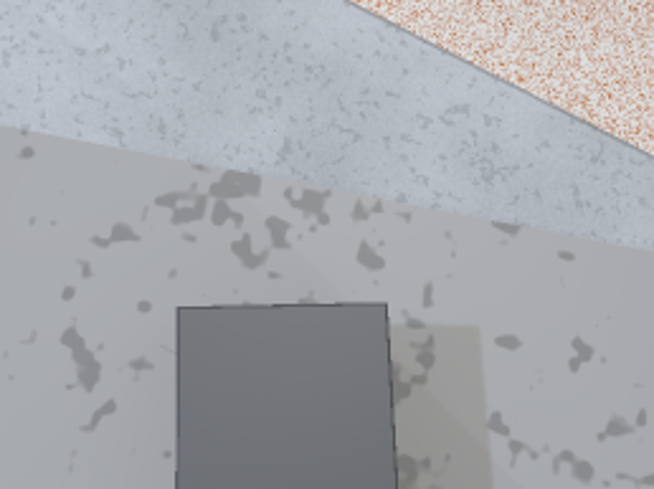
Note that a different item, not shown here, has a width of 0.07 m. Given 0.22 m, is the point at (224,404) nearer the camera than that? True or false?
true
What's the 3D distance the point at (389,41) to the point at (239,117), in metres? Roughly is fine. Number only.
0.04
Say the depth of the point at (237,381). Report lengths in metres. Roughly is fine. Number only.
0.17
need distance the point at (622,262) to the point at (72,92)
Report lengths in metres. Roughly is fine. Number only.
0.11
